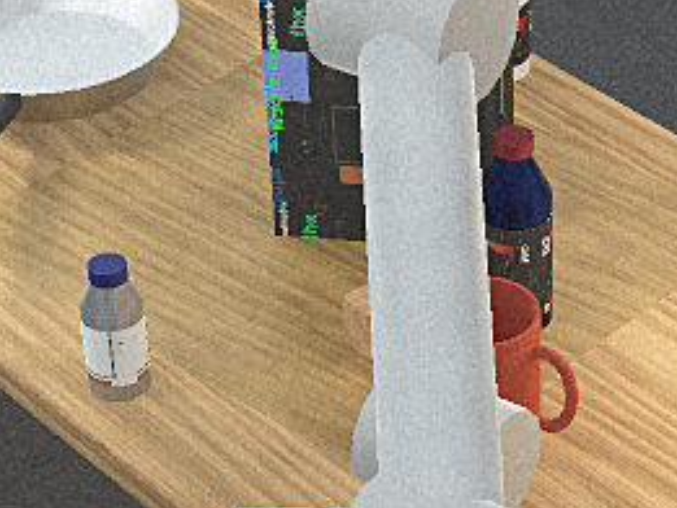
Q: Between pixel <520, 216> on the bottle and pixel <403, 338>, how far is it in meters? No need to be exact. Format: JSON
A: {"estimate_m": 0.6}
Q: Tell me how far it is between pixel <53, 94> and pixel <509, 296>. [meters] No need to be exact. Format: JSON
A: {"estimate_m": 0.6}
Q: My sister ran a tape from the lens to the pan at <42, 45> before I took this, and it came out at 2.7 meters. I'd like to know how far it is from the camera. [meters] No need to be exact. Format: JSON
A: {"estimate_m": 2.7}
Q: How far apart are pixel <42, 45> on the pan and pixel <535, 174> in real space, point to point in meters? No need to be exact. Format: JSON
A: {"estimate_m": 0.6}
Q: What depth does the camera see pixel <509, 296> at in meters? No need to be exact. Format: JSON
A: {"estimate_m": 2.2}
